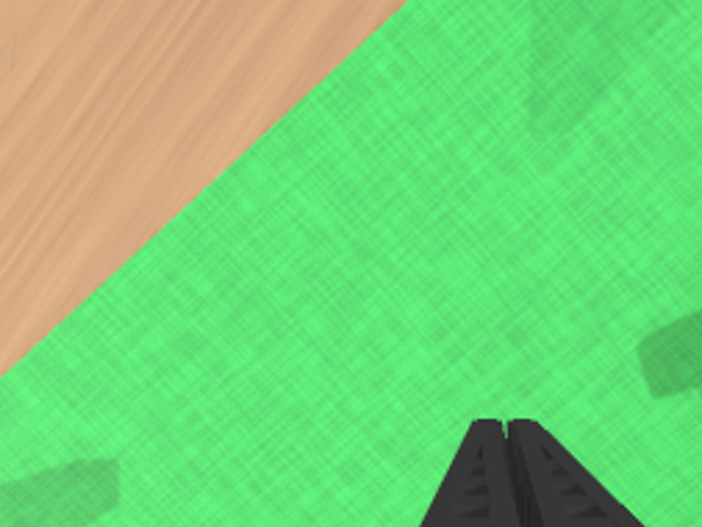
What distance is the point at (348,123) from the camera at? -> Estimated at 264 millimeters.
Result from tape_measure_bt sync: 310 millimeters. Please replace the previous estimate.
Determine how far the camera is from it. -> You said it's 310 millimeters.
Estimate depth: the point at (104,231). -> 329 millimeters from the camera.
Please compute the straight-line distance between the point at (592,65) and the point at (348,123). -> I get 85 millimeters.
